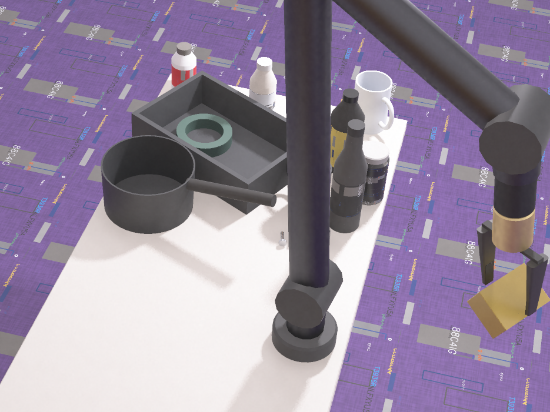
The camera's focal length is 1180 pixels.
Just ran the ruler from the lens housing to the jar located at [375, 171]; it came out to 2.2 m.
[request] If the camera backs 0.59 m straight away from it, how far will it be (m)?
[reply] That comes to 2.79 m.
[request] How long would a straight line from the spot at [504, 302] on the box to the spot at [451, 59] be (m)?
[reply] A string stretched from the spot at [504, 302] on the box to the spot at [451, 59] would measure 0.41 m.
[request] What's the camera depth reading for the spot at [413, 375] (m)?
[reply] Relative to the camera, the spot at [413, 375] sits at a depth of 2.79 m.
